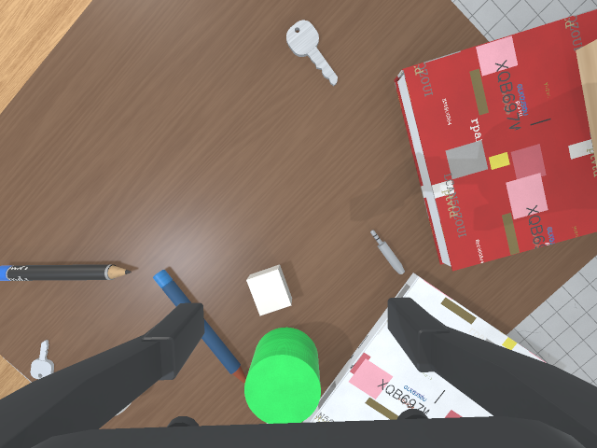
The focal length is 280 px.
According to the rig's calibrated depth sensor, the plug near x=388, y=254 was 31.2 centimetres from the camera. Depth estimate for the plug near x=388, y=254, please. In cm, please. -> 31.2 centimetres.
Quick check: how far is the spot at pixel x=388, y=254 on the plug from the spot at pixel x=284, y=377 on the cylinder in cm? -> 16.8 centimetres.
